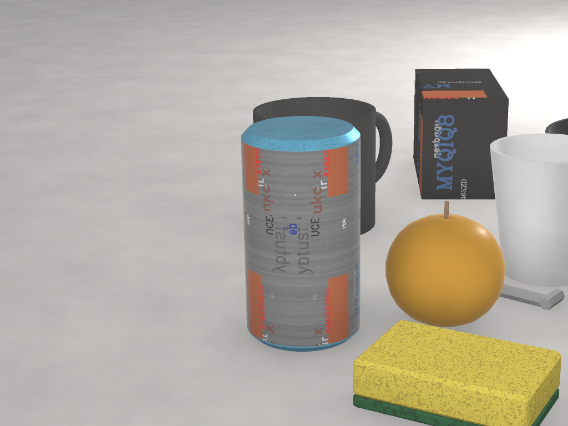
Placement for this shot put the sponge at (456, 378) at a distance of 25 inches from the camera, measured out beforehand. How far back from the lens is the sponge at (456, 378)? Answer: 25 inches
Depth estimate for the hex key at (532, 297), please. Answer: 32 inches
